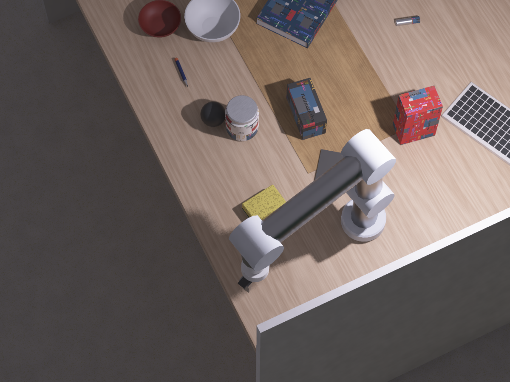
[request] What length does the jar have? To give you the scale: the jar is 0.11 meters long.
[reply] Based on your figure, 0.11 meters.
